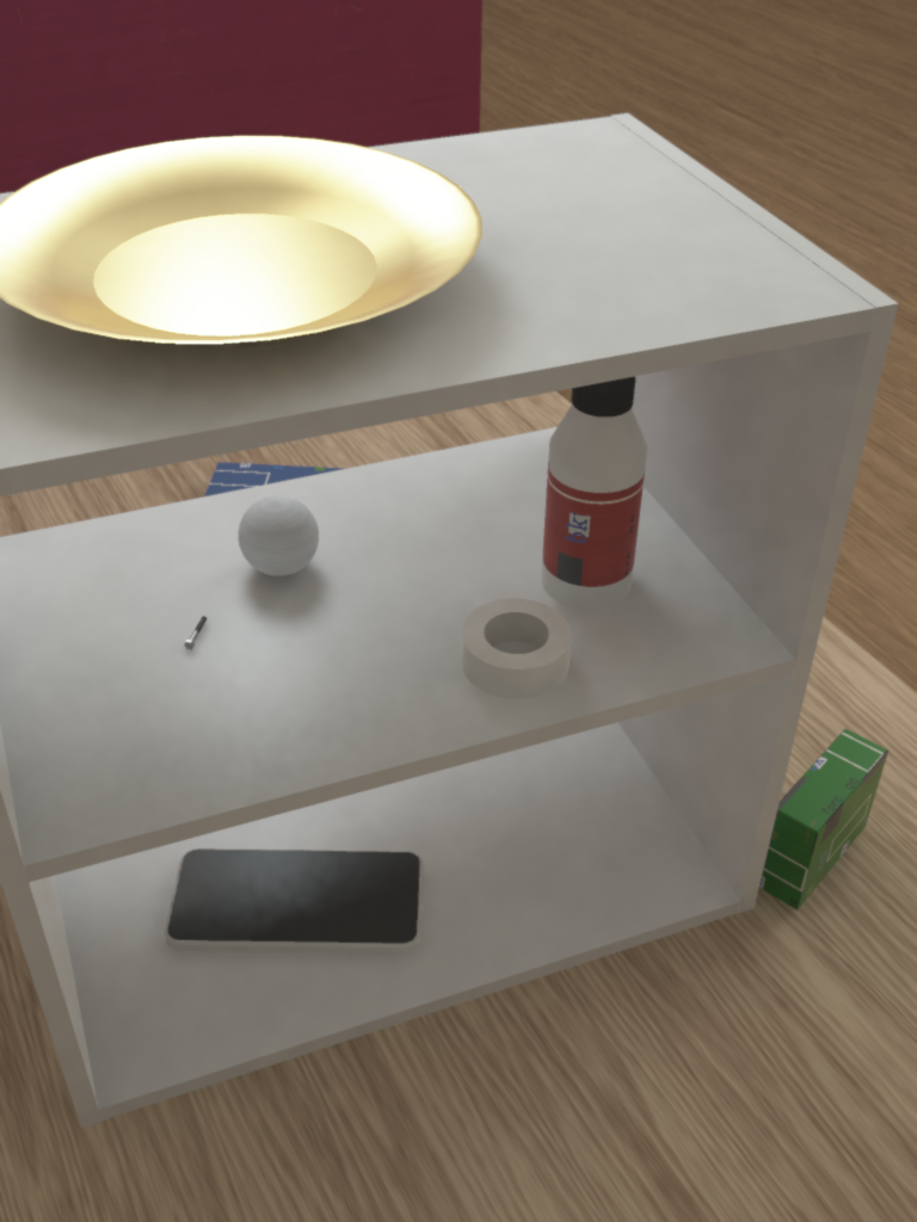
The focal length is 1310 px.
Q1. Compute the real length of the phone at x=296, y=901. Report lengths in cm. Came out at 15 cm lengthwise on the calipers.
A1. 15 centimetres.

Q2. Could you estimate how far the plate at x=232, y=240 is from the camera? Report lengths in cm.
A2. 59.2 centimetres.

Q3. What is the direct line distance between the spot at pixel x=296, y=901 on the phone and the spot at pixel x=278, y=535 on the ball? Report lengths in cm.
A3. 23.3 centimetres.

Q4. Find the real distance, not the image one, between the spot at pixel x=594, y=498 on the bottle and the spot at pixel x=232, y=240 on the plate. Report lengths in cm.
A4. 21.5 centimetres.

